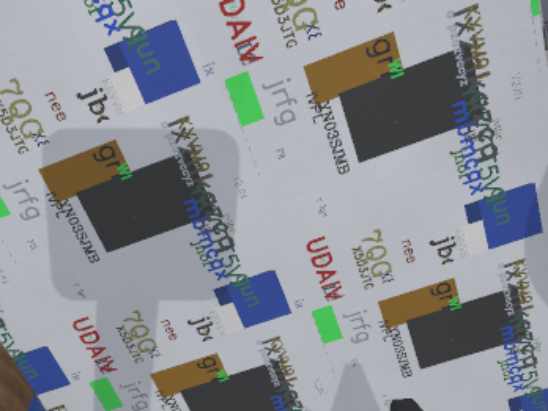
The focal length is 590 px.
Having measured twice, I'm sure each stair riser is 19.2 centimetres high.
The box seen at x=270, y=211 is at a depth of 13.5 centimetres.
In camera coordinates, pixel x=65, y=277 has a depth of 13.7 centimetres.
